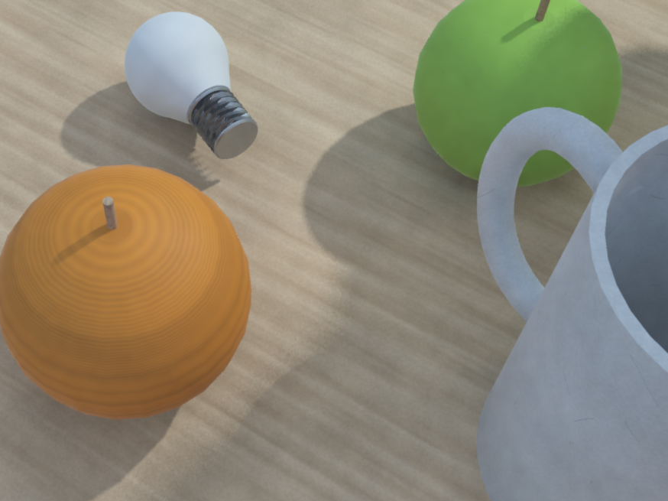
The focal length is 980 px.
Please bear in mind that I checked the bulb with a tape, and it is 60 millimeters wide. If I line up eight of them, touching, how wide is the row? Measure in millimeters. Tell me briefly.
Going by the figure you gave, it's 480 millimeters.
